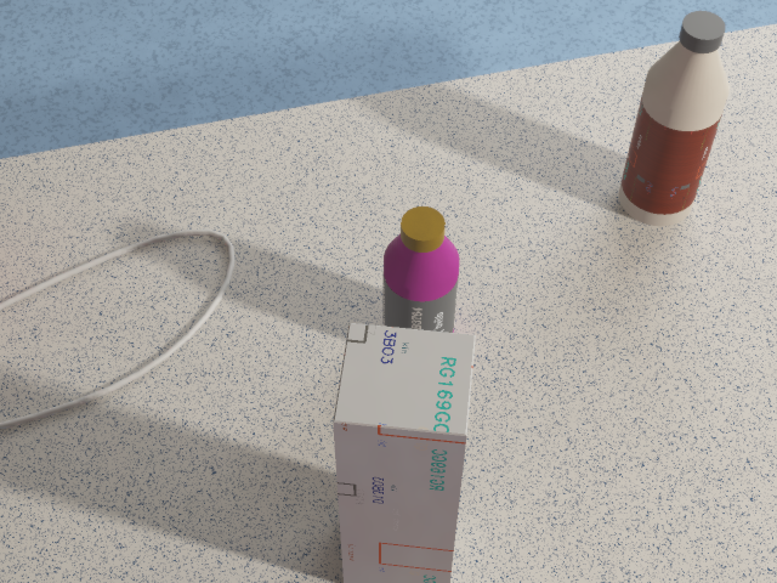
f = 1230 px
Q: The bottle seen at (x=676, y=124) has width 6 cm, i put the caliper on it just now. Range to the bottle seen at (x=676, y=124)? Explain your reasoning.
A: Actual size = 6.0 cm (given)
Endpoints: (638, 105), (716, 130)
Size in the image = sqrt((716 - 638)**2 + (130 - 105)**2) = 82 px
Distance from the camera = focal length * actual size / size in the image = 1230 * 6.0 / 82 = 90.0 cm
